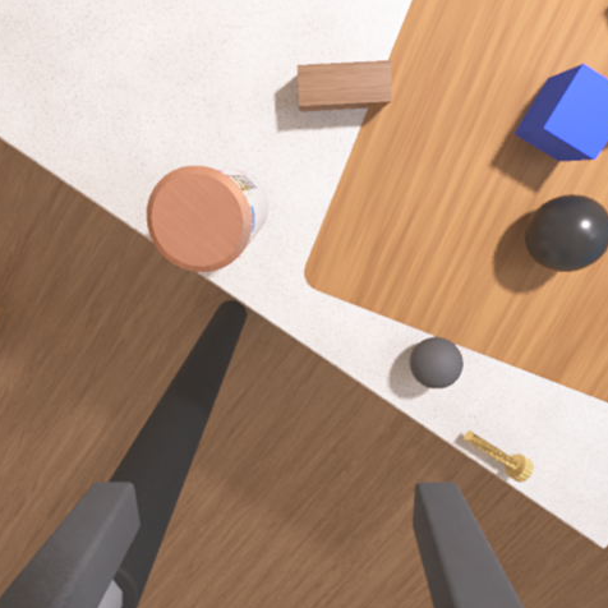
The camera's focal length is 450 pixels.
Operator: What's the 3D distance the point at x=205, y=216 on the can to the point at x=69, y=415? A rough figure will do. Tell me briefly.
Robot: 1.43 metres or so.
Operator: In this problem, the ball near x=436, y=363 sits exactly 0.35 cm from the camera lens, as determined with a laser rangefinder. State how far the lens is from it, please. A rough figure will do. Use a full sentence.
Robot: I think there's been a mix-up: it looks like 0.35 metres, not 0.35 cm.
